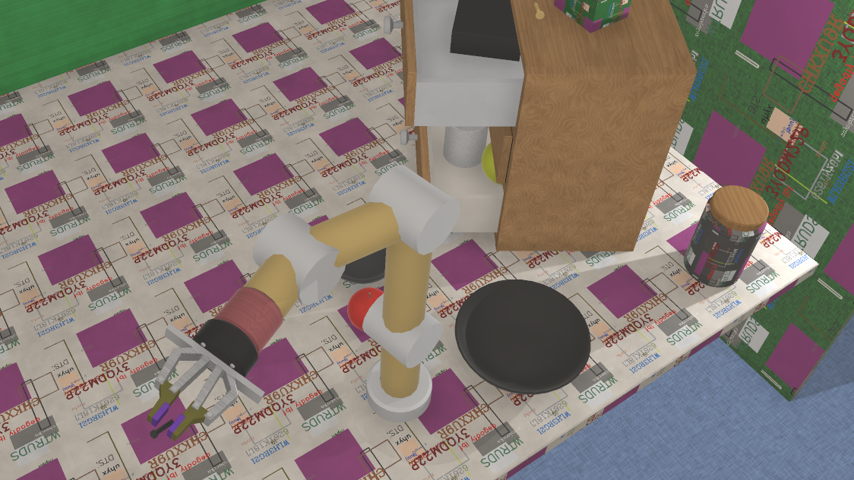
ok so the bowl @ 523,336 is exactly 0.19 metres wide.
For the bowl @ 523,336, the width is 0.19 metres.
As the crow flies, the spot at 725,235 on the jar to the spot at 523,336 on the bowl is 0.33 metres.
